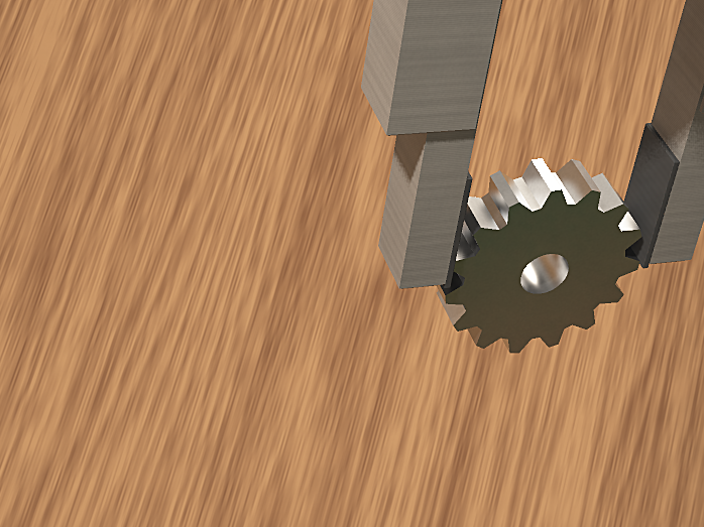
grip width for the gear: 2.2 inches
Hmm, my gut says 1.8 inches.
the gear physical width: 2.2 inches
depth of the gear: 17.5 inches
